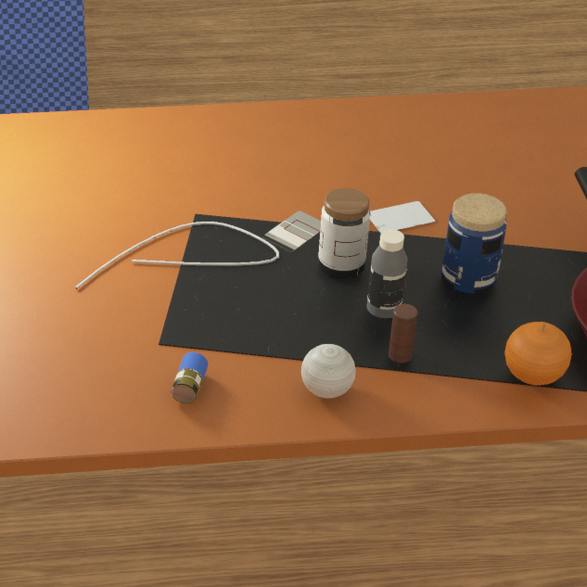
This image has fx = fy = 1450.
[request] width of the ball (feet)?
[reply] Approx. 0.2 feet
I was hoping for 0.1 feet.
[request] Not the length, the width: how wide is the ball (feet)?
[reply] Approx. 0.2 feet
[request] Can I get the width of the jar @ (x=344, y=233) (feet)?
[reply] Approx. 0.2 feet
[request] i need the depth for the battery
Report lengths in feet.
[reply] Approx. 5.8 feet
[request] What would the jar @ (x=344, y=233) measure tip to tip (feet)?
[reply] Approx. 0.4 feet
